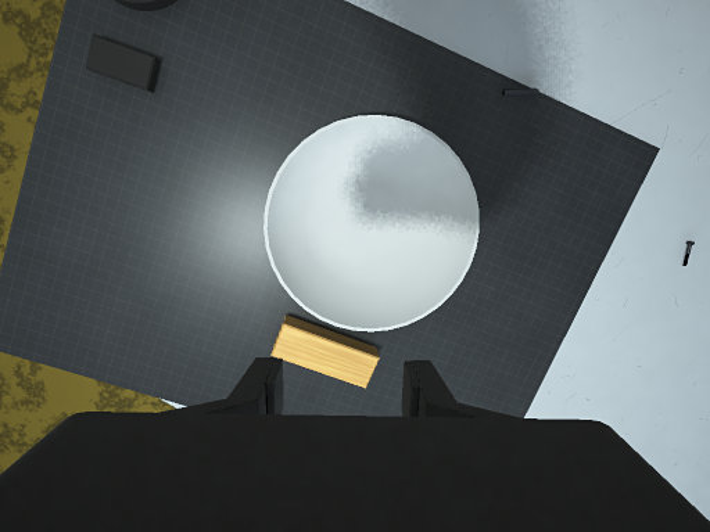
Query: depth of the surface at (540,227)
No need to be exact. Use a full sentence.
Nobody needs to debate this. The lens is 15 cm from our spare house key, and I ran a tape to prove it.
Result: Measured from the camera, the surface at (540,227) is 42 cm away.
